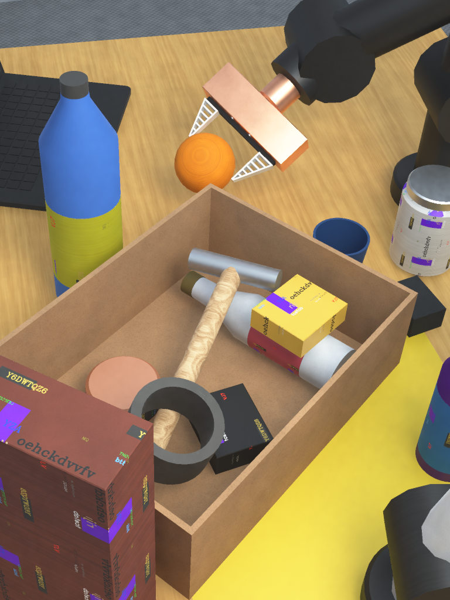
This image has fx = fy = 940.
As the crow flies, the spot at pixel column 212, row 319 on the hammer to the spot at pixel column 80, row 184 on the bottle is 211 millimetres.
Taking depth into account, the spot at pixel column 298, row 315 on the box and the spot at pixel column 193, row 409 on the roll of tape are 169 millimetres apart.
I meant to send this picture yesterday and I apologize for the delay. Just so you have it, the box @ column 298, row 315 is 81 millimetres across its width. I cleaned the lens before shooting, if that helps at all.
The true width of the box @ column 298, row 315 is 81 millimetres.
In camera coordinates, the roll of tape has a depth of 989 millimetres.
